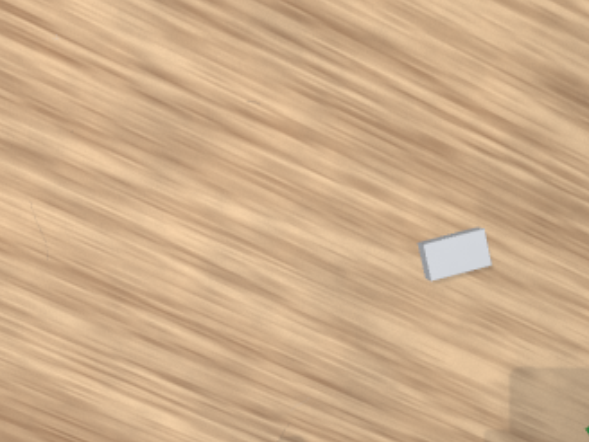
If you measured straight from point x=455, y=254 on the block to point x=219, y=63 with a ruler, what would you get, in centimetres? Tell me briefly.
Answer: The 3D distance between point x=455, y=254 on the block and point x=219, y=63 comes to 15 centimeters.
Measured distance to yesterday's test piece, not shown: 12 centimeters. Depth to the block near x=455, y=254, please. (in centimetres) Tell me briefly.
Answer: The block near x=455, y=254 has a depth from the camera of 25 centimeters.
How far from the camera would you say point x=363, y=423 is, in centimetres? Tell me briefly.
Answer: Point x=363, y=423 has a depth from the camera of 27 centimeters.
